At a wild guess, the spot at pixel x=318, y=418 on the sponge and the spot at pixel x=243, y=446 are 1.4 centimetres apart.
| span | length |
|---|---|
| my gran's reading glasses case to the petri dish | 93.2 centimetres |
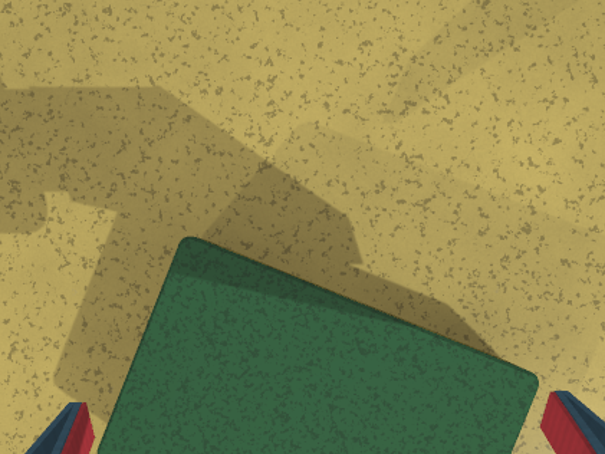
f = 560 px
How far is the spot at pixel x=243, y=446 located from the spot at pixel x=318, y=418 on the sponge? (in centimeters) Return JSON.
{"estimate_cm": 2.3}

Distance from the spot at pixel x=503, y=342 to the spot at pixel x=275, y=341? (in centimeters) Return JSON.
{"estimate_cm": 7.8}

